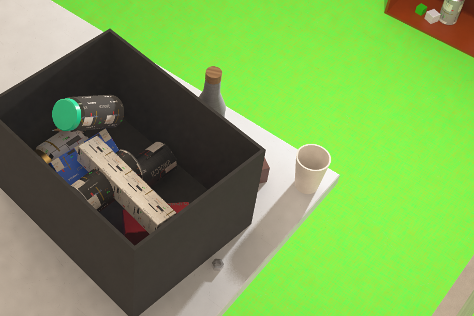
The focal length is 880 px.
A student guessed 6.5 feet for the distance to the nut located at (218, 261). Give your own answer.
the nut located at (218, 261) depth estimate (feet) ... 5.2
